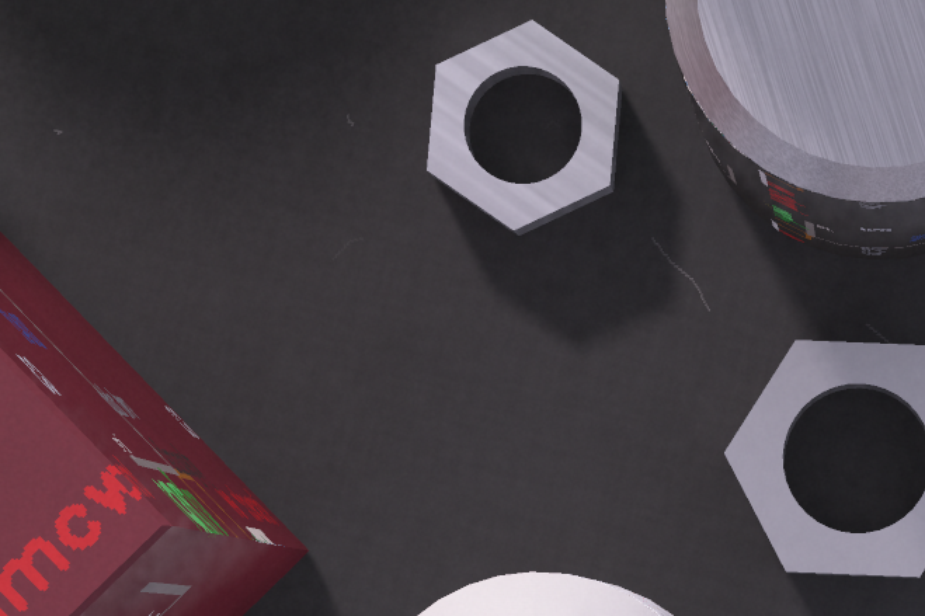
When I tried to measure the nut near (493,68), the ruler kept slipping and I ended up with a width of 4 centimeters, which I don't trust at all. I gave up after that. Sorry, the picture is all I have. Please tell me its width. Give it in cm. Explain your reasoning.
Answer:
Distance ≈ 98.3 cm
Opposite edges: (437, 67), (612, 188)
Apparent size = √((612 - 437)² + (188 - 67)²) = 213 px
Focal length ≈ 7040 px
Actual size = distance · apparent size / focal length = 98.3 · 213 / 7040 = 3.0 cm
